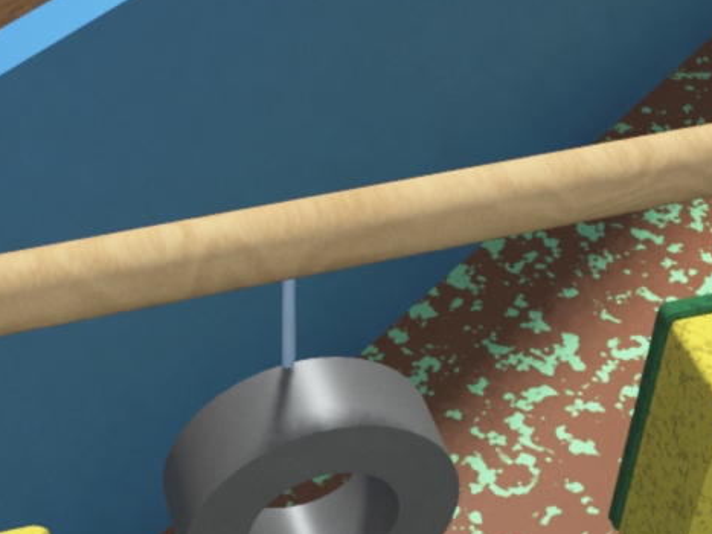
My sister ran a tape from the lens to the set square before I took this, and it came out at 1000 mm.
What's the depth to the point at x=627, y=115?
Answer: 1009 mm
